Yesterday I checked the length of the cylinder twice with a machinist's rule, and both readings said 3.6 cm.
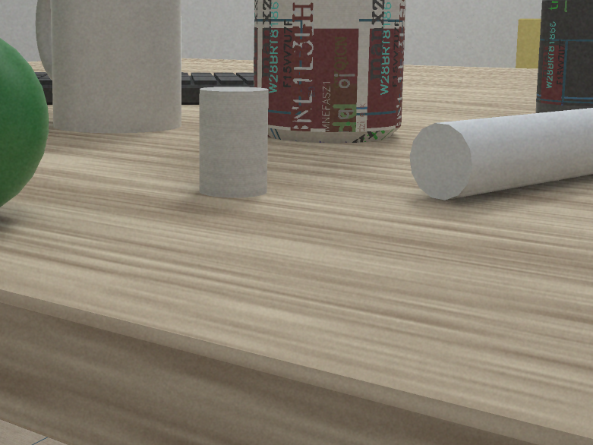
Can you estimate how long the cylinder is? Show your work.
Actual size = 3.6 cm (given)
So the length is 3.6 cm.
